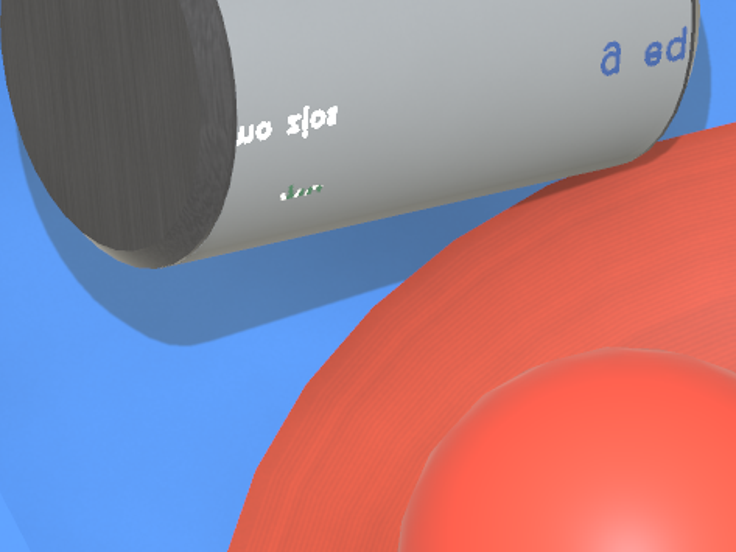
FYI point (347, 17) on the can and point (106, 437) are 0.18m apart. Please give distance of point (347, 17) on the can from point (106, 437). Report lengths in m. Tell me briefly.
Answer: Measured in 3D, the distance from point (347, 17) on the can to point (106, 437) is 0.18m.
